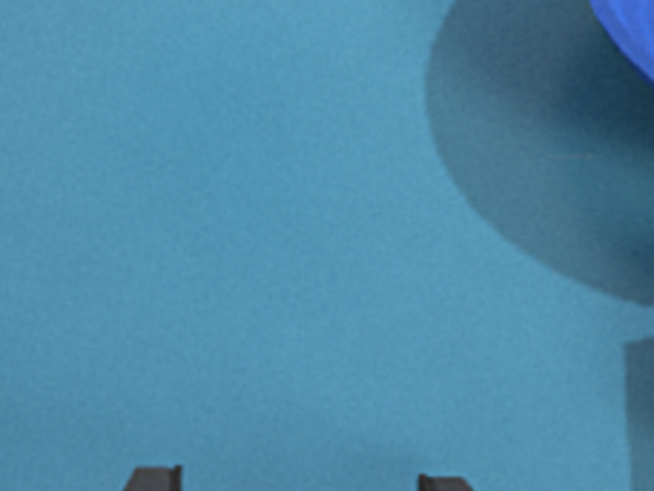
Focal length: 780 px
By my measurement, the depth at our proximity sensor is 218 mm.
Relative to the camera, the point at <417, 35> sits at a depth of 194 mm.
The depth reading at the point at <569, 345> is 149 mm.
